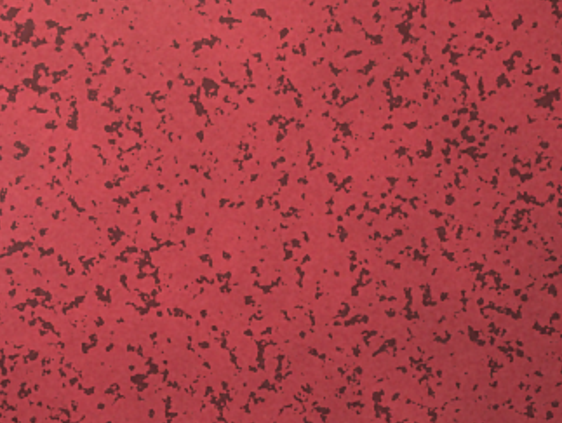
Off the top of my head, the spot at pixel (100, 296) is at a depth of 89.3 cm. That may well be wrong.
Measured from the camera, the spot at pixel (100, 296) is 34.2 cm away.
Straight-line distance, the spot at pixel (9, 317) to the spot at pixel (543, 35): 35.8 cm.
